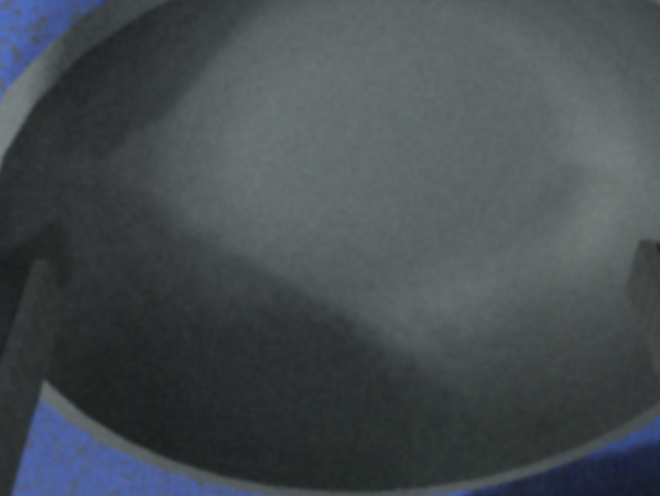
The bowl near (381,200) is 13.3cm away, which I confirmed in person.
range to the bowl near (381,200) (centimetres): 13.3
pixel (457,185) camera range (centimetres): 13.1
